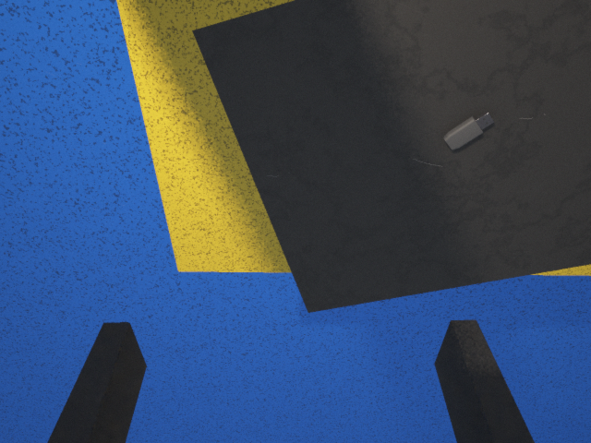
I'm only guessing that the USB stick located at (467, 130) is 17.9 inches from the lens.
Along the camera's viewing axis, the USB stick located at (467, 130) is 15 inches out.
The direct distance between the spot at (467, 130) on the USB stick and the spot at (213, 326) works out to 69.8 inches.
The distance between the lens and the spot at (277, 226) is 18.2 inches.
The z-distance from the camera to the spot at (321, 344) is 82.1 inches.
